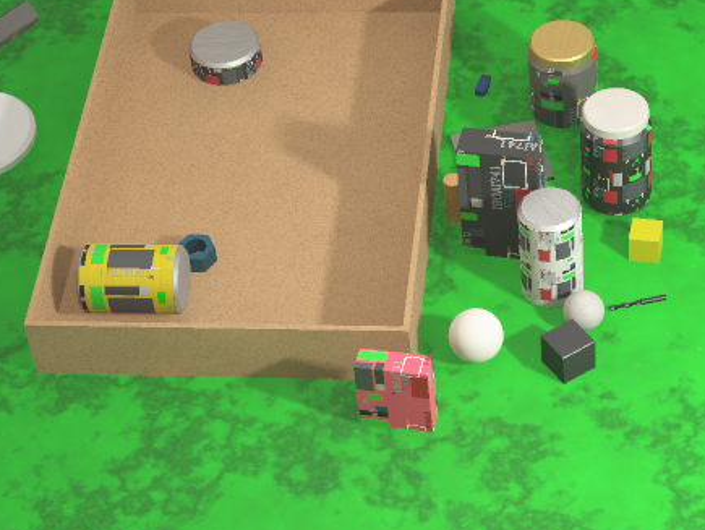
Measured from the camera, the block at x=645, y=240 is 2.5 m away.
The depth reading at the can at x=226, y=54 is 2.7 m.
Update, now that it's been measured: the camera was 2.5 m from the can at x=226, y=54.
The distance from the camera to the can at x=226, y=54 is 2.5 m.
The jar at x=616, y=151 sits 2.3 m from the camera.
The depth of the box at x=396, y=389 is 2.1 m.
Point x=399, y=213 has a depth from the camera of 2.3 m.
